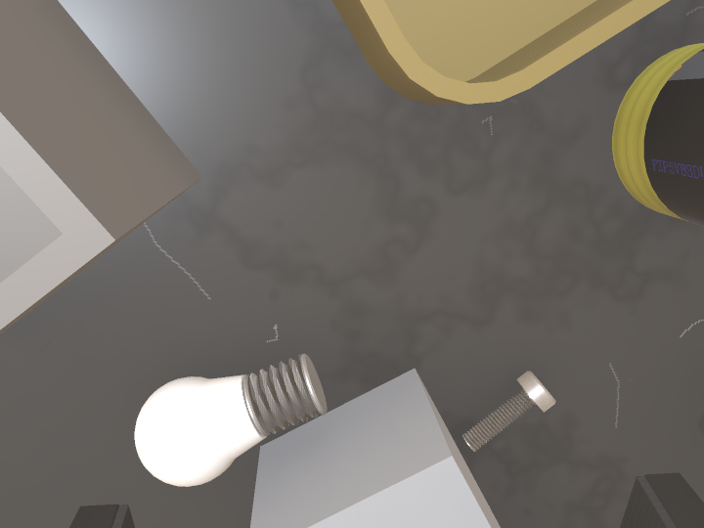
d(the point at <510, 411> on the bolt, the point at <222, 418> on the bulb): 0.08 meters
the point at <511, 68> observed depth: 0.12 meters
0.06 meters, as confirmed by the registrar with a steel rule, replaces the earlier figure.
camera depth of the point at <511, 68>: 0.06 meters
